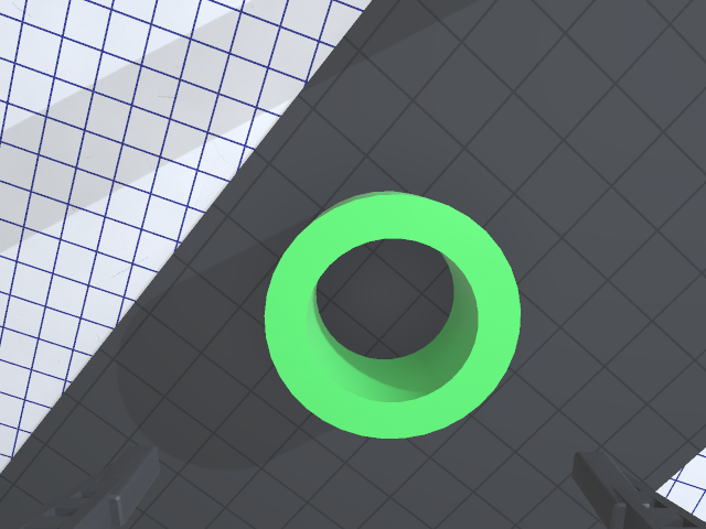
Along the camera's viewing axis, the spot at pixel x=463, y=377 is 19.5 centimetres out.
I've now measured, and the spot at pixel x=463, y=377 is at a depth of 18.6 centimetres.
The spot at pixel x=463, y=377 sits 18.6 centimetres from the camera.
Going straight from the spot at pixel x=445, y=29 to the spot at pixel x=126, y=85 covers 15.5 centimetres.
